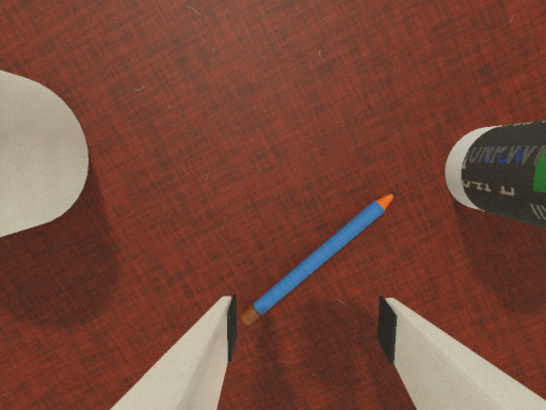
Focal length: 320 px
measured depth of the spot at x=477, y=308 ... 18.4 cm
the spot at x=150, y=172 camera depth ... 17.1 cm
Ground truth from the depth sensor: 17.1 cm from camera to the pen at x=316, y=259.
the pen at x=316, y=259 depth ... 17.1 cm
